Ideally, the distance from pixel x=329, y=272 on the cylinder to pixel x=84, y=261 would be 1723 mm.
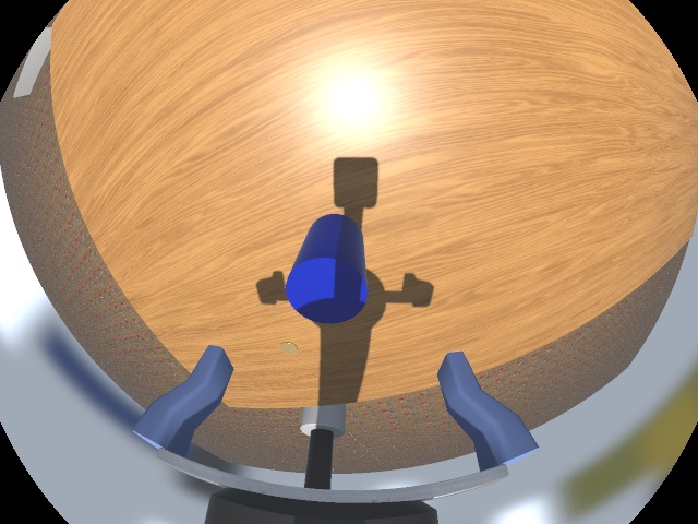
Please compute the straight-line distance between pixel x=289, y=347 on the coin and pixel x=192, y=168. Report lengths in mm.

229

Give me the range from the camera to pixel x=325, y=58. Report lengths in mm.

133

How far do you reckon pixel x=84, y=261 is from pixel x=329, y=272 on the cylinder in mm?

2218

